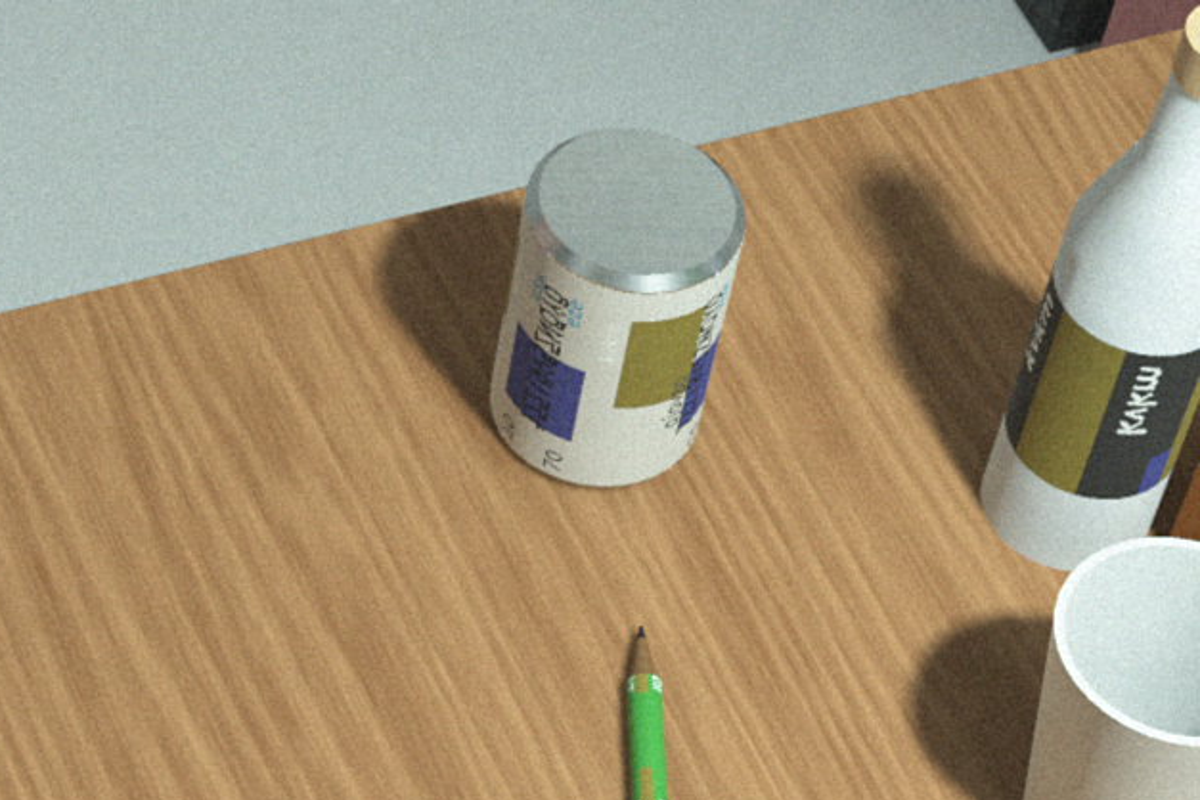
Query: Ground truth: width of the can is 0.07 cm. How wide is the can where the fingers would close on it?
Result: I think there's been a mix-up: it looks like 0.07 m, not 0.07 cm.
